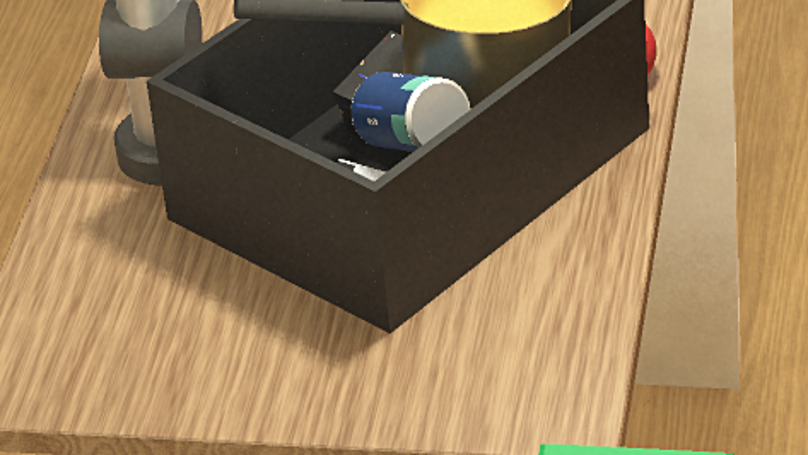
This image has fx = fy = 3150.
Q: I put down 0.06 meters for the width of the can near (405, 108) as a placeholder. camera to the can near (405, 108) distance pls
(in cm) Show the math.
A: Real span ≈ 7.0 cm
Edge pixels: (405, 149), (414, 76)
Apparent span = √((414 − 405)² + (149 − 76)²) = 74 px
Depth = focal length × real span ÷ apparent span = 3150 × 7.0 ÷ 74 = 298.0 cm
